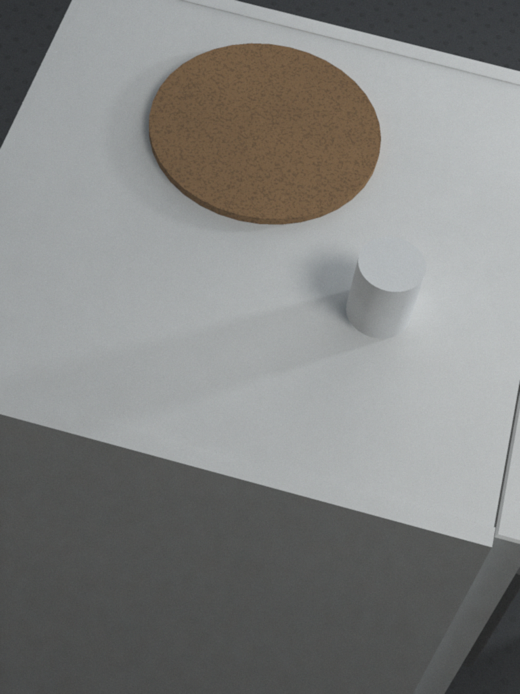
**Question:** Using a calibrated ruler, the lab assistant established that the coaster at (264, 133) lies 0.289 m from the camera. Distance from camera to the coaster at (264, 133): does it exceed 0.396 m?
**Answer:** nope

